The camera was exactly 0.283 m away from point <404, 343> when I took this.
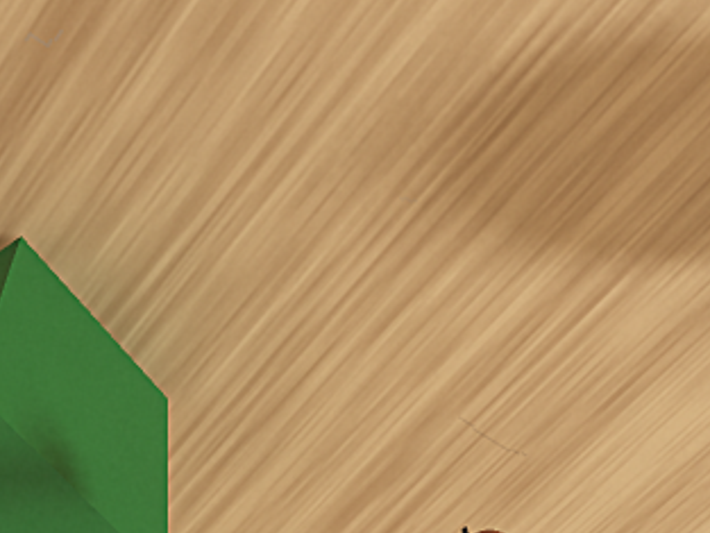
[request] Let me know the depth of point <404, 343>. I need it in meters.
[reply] 0.283
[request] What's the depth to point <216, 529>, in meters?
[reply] 0.306
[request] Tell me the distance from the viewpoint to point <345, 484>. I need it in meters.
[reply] 0.306
